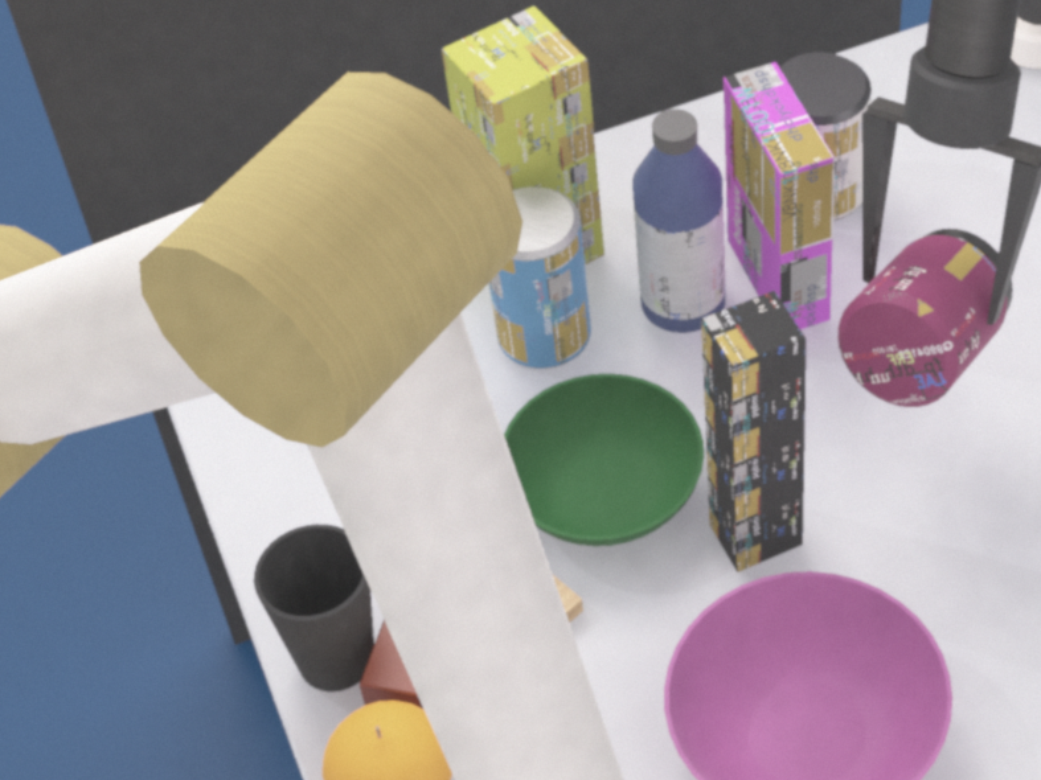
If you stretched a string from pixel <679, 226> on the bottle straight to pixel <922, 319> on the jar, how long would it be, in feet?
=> 0.7
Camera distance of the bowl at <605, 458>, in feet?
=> 4.7
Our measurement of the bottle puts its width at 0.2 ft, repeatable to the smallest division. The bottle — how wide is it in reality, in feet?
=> 0.2
